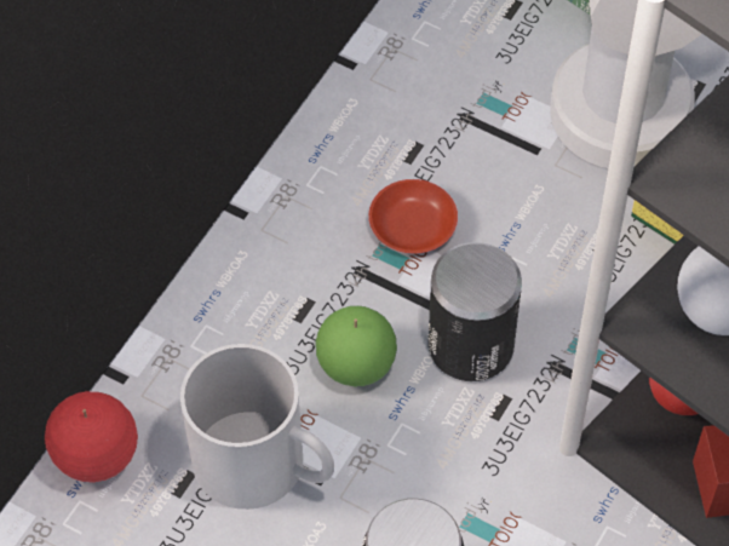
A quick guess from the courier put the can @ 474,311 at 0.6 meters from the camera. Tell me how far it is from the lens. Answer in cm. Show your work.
Actual span ~ 7.1 cm
Edge pixels: (430, 308), (517, 316)
Span in the image = sqrt((517 - 430)**2 + (316 - 308)**2) = 87 px
Focal length ~ 1930 px
Depth = focal length * actual span / span in the image = 1930 * 7.1 / 87 = 157.5 cm
